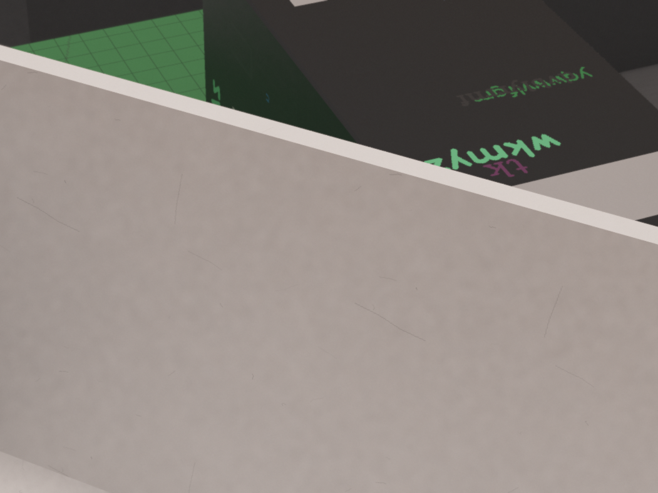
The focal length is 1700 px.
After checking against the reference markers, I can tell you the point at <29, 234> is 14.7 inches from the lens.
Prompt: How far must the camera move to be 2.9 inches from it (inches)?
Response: 11.8 inches

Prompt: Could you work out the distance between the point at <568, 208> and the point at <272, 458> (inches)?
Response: about 4.1 inches

